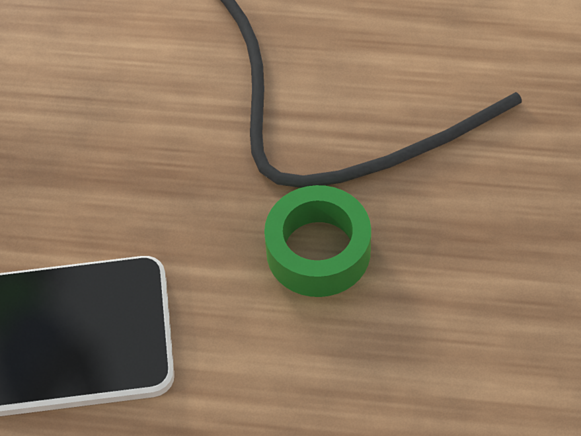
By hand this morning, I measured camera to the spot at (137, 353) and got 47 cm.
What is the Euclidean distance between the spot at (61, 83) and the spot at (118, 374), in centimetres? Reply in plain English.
From the spot at (61, 83) to the spot at (118, 374) it is 12.8 cm.
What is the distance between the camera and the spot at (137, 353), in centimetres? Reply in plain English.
The spot at (137, 353) is at a depth of 47 cm.
